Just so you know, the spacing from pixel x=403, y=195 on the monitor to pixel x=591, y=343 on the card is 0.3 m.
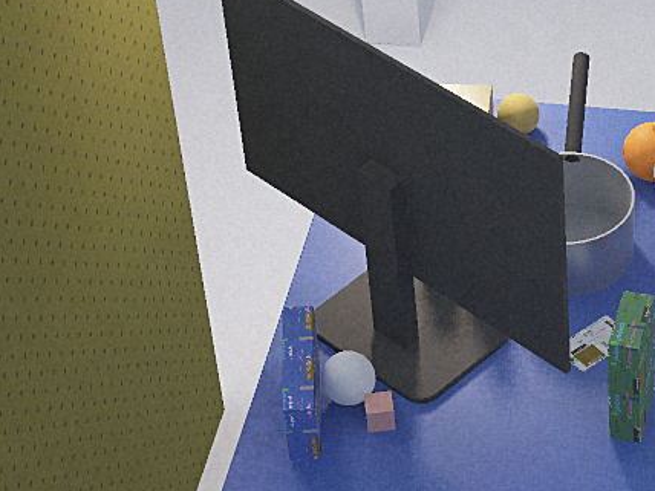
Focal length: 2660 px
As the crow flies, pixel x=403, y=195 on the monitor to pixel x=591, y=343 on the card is 0.3 m.
